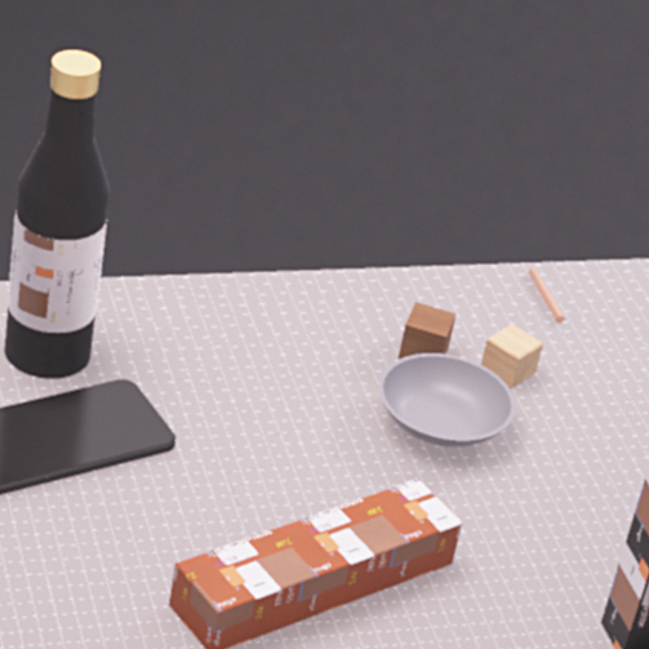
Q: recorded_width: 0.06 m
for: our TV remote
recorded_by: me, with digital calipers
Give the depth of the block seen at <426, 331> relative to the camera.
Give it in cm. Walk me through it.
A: Physical size ~ 3.3 cm
Endpoints: (405, 330), (450, 341)
Apparent size = sqrt((450 - 405)**2 + (341 - 330)**2) = 46 px
Focal length ~ 2290 px
Depth = focal length * physical size / apparent size = 2290 * 3.3 / 46 = 164.3 cm
